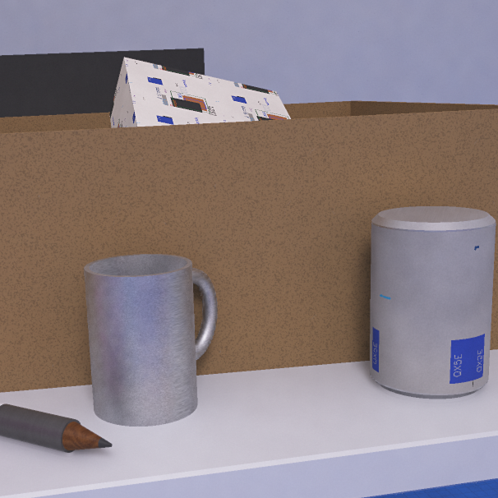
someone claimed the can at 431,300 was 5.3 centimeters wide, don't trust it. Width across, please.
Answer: 7.1 centimeters
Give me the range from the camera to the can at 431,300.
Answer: 49 centimeters
